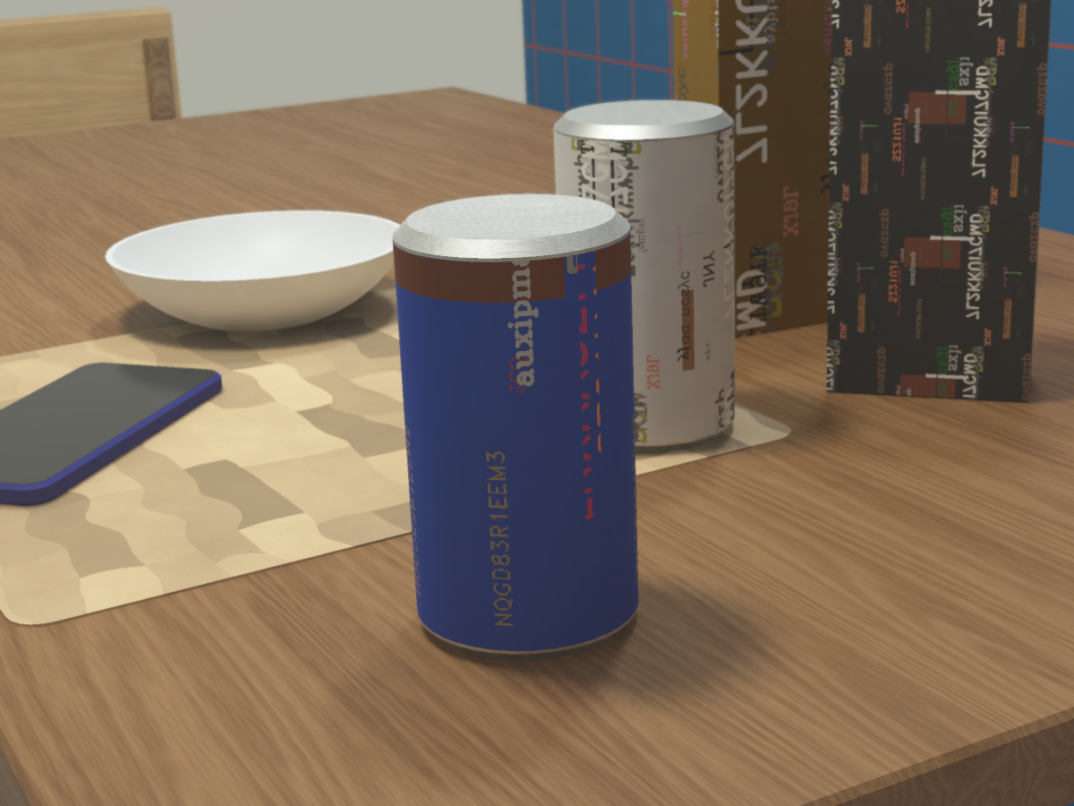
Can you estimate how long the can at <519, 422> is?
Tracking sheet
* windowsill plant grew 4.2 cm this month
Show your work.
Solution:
Distance from the camera: about 49.2 cm
Endpoints: (508, 194), (539, 659)
Size in the image = sqrt((539 - 508)^2 + (659 - 194)^2) = 466 px
Focal length: about 1730 px
Physical size = distance from the camera * size in the image / focal length = 49.2 * 466 / 1730 = 13.3 cm
